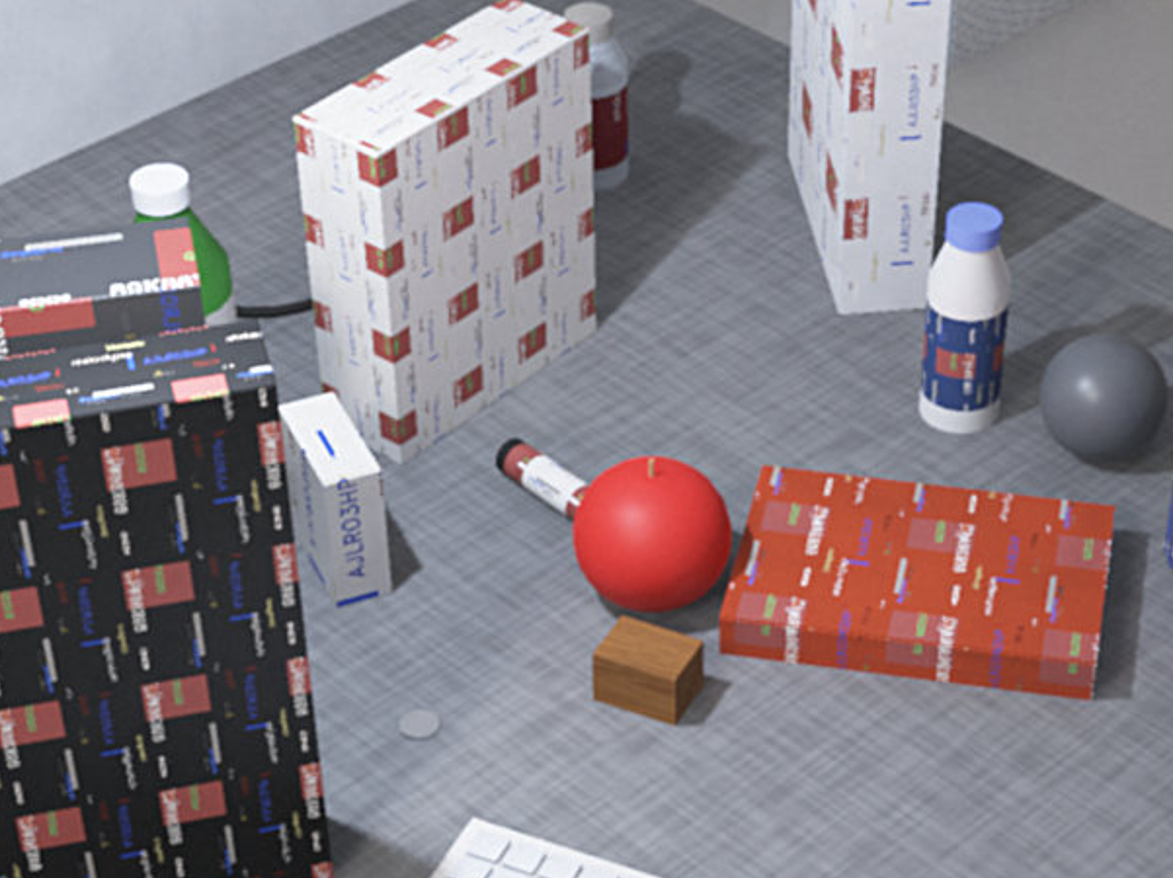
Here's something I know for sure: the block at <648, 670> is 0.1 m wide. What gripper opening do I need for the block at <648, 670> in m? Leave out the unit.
0.1
